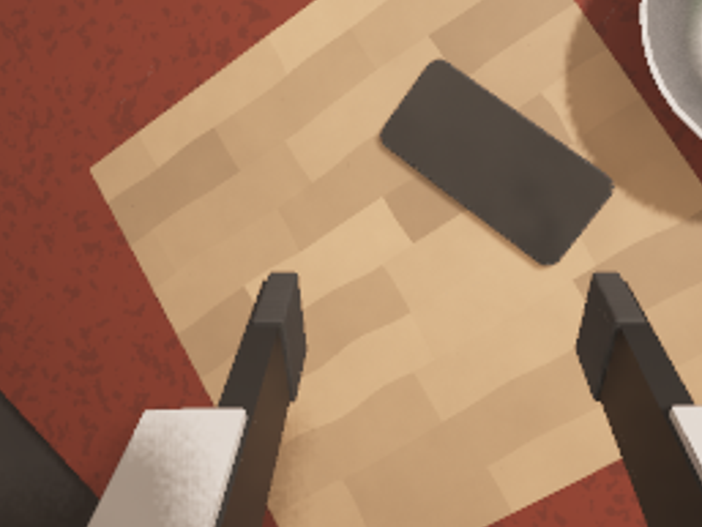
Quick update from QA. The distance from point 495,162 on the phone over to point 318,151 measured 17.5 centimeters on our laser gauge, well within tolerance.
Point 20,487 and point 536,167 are 73.5 centimeters apart.
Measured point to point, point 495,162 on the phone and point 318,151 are 17.5 centimeters apart.
